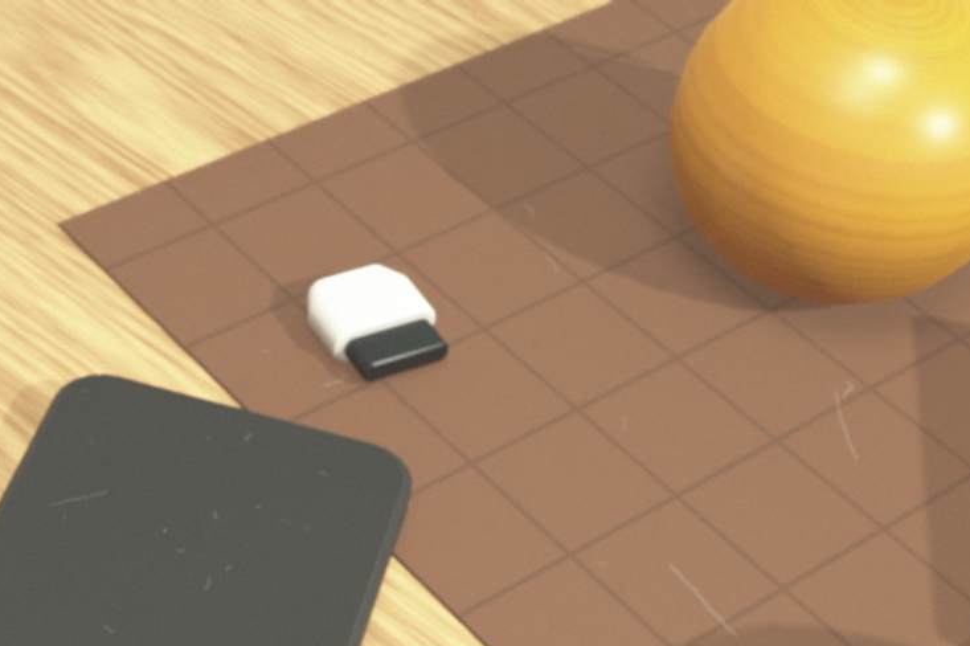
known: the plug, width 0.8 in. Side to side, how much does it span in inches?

0.8 in.

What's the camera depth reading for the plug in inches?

14.6 in.

